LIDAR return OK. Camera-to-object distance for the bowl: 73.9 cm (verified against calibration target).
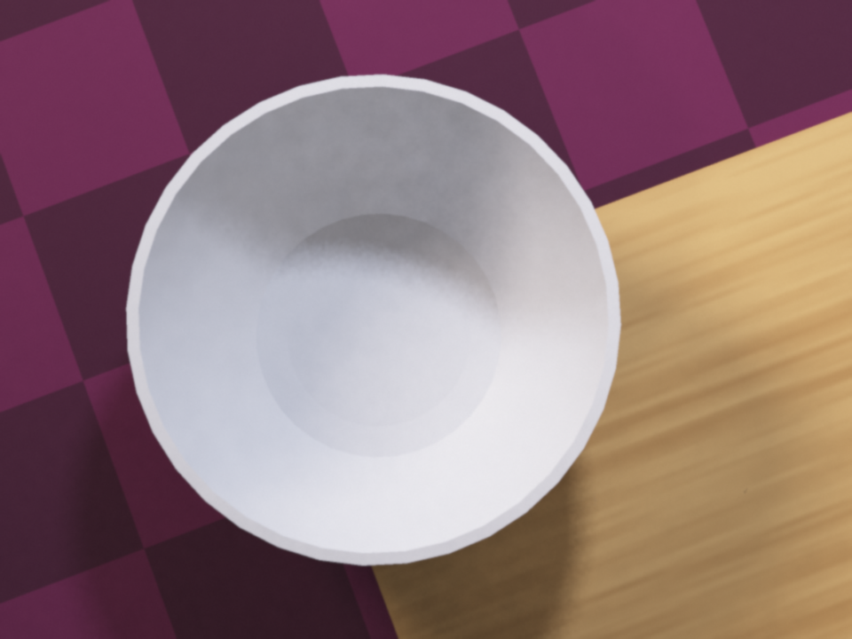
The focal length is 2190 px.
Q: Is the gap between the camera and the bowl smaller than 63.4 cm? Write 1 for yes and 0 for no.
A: 0
